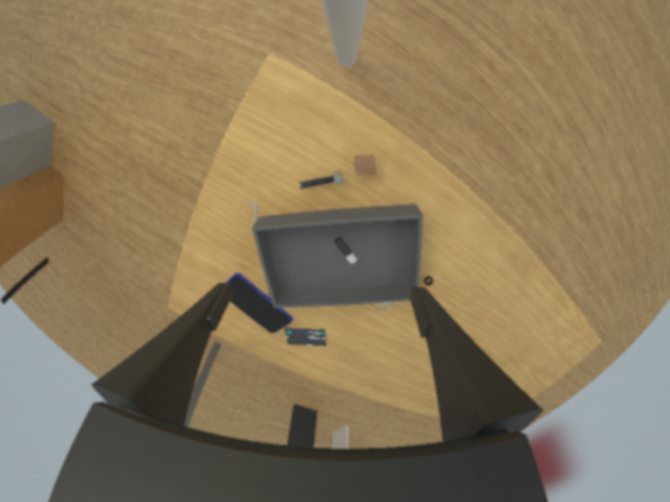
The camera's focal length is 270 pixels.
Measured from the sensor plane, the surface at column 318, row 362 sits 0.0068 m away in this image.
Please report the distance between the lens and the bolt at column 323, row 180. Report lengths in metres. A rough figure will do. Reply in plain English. Close to 0.37 m.
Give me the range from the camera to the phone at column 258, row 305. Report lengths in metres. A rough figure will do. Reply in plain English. Somewhere near 0.5 m.
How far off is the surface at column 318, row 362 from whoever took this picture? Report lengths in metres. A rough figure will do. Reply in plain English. About 0.59 m, going by the photo. Is 0.0068 m a typo?
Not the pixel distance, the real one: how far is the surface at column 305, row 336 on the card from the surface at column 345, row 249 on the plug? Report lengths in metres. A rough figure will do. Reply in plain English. It comes to 0.23 m.
